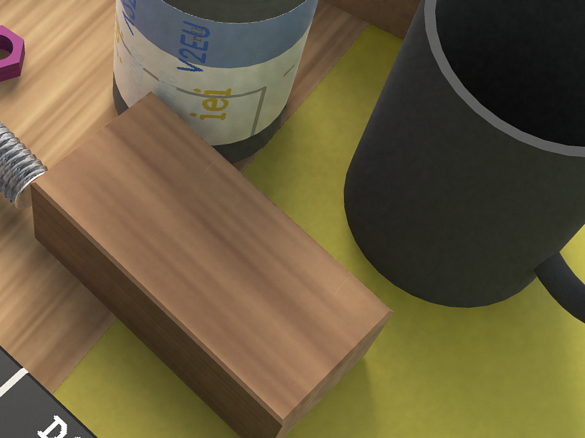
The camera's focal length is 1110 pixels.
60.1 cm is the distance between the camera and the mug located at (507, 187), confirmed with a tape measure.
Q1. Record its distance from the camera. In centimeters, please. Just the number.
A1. 60.1

